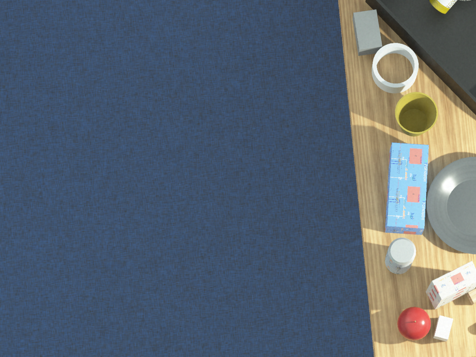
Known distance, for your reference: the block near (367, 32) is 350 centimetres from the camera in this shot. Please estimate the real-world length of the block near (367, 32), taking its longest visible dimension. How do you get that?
Distance = 350.0 cm, as given
Edge pixels: (364, 11), (370, 53)
Apparent size = √((370 - 364)² + (53 - 11)²) = 42 px
Focal length ≈ 1720 px
Real size = distance · apparent size / focal length = 350.0 · 42 / 1720 = 8.5 cm
